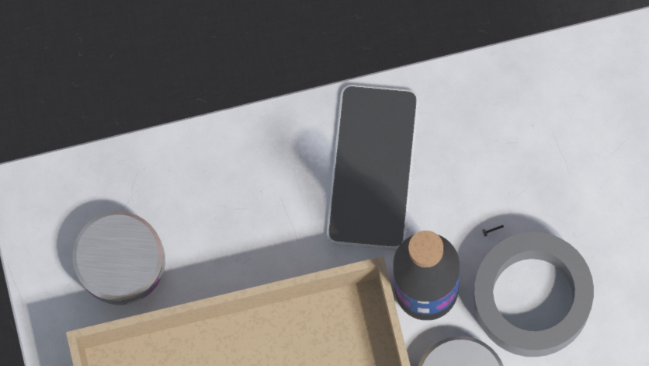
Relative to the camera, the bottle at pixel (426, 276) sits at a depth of 258 cm.
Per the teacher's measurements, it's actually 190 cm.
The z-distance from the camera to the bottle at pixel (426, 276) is 190 cm.
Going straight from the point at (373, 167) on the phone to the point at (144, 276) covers 18 cm.
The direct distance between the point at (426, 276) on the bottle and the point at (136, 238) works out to 23 cm.
